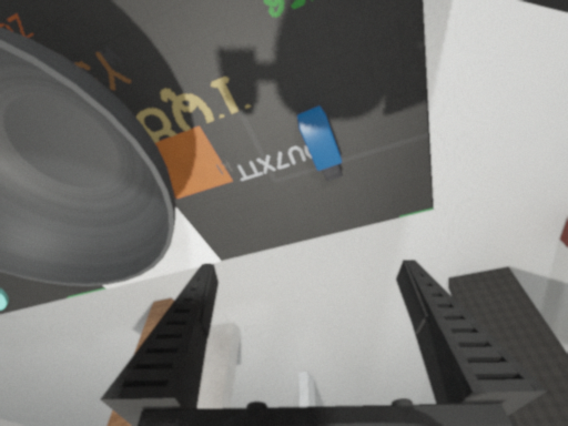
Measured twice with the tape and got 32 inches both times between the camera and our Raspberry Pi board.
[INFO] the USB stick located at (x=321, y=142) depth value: 7.5 inches
